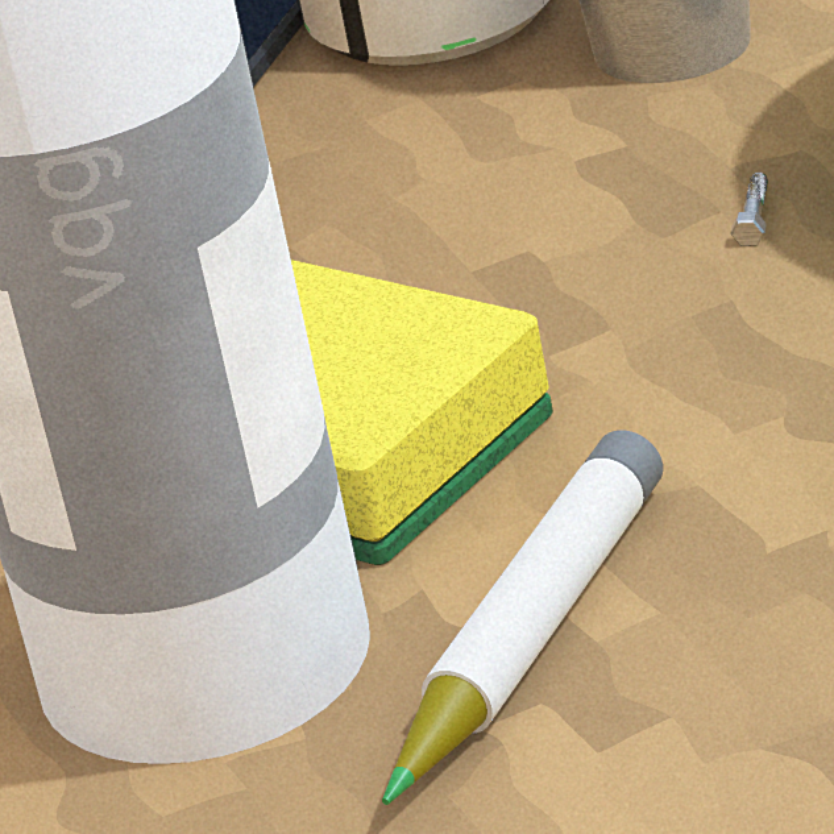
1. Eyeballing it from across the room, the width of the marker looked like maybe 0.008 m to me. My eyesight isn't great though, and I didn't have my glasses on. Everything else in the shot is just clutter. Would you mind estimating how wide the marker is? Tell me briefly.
Approximately 0.016 m.
